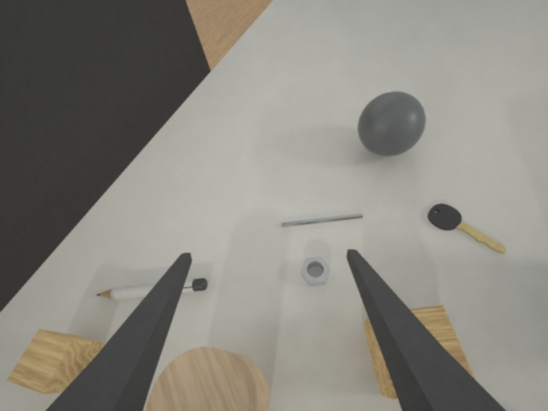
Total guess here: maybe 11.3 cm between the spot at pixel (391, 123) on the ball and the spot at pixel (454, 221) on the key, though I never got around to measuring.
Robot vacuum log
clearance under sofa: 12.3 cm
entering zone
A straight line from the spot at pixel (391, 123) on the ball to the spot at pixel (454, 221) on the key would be 9.2 cm long.
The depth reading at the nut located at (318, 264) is 19.8 cm.
